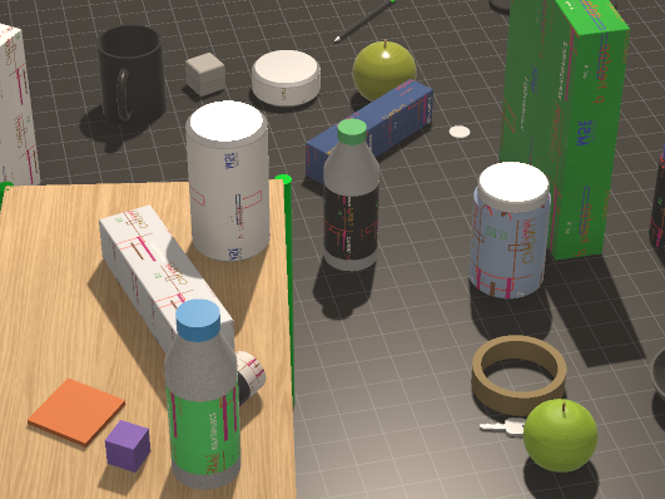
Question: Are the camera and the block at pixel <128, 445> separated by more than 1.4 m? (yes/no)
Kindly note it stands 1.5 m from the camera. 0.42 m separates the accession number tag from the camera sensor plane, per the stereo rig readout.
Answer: yes

